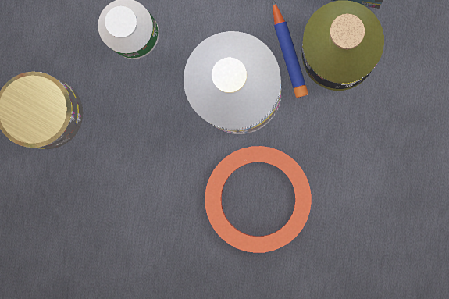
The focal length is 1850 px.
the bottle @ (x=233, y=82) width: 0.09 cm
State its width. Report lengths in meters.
That 0.09 cm doesn't fit this picture. I'd estimate 0.09 meters.
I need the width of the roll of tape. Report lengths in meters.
0.11 meters.
